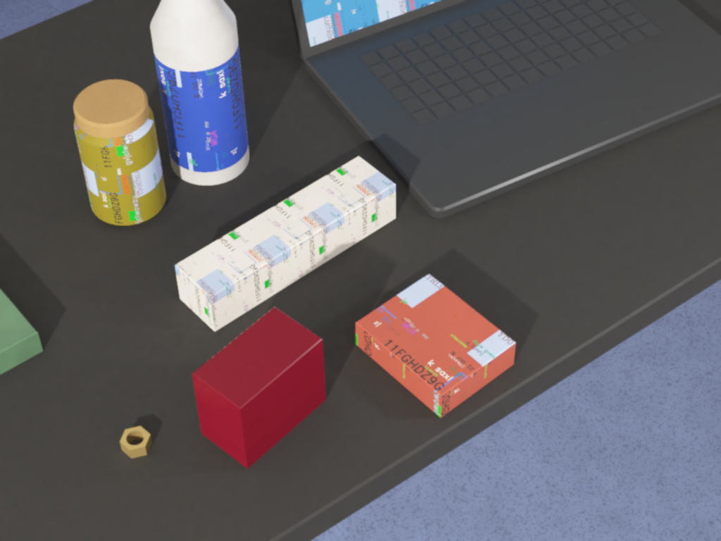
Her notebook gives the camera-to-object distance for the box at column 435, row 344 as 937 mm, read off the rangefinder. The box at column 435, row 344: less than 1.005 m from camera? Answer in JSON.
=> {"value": true}
